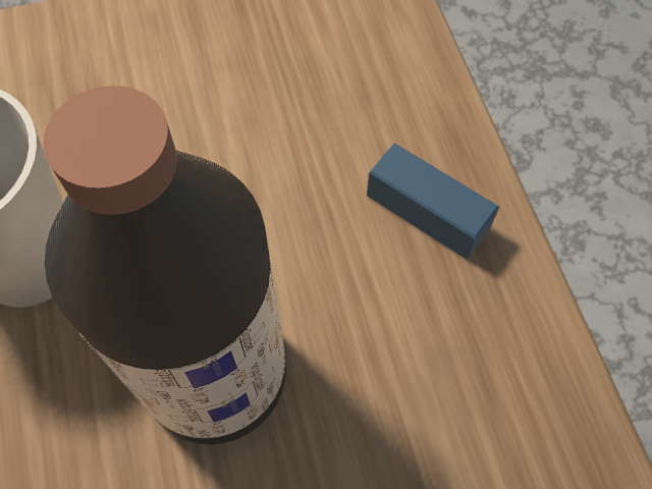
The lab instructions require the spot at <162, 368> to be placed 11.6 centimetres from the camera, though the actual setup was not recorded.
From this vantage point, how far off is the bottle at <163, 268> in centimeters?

20.2 cm.

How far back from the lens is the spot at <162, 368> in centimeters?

23.3 cm.

